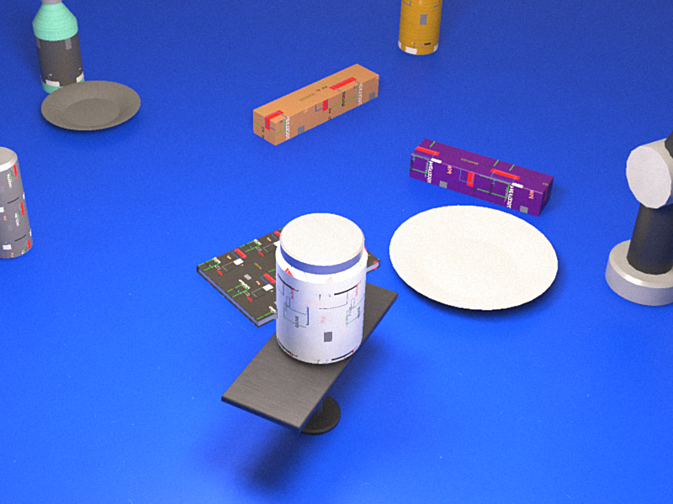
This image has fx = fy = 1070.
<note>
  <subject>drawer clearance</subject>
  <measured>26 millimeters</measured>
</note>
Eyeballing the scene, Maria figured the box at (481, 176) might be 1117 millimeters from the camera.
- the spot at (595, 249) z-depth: 1361 millimeters
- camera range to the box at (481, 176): 1418 millimeters
